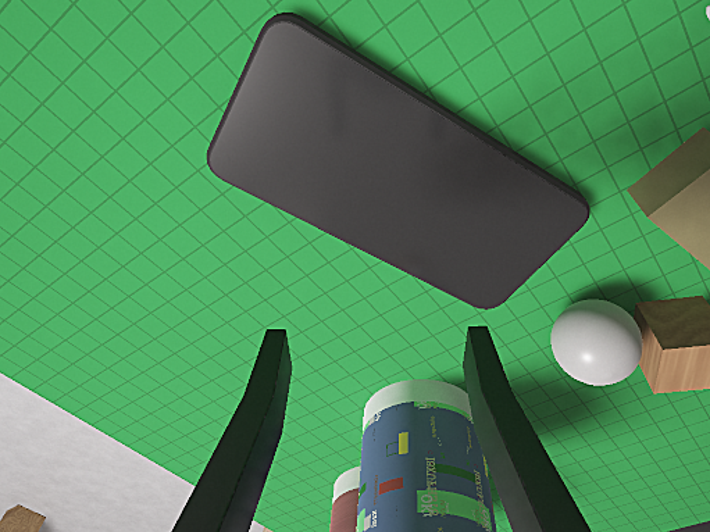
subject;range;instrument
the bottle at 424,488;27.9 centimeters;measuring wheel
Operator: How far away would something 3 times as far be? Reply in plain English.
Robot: It works out to 83.7 centimeters.
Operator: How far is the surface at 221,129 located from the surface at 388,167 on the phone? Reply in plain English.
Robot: 7.7 centimeters
